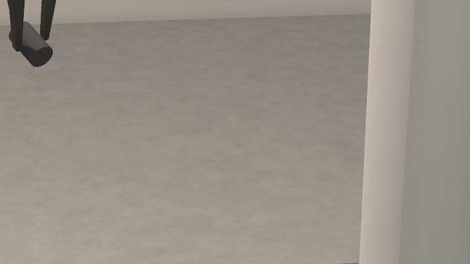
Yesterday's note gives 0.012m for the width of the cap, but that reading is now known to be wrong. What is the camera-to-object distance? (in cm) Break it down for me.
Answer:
True size ~ 1.9 cm
Opposite edges: (22, 53), (41, 36)
Size in pixels = sqrt((41 - 22)**2 + (53 - 36)**2) = 25 px
Focal length ~ 1140 px
Distance = focal length * true size / size in pixels = 1140 * 1.9 / 25 = 86.6 cm
